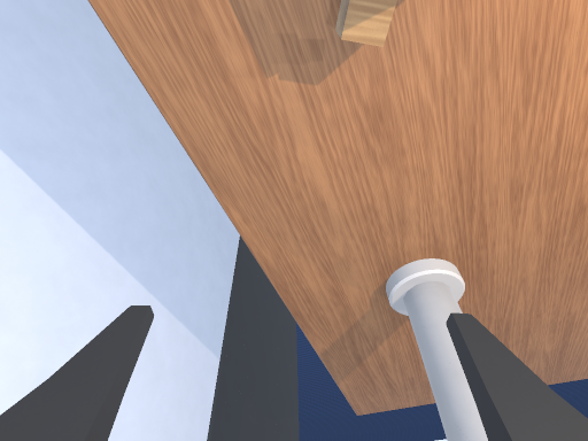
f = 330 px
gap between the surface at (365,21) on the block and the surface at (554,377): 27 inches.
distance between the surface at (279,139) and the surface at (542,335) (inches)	20
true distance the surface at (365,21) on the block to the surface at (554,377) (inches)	27
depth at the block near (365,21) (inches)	8
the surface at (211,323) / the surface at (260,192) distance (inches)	28
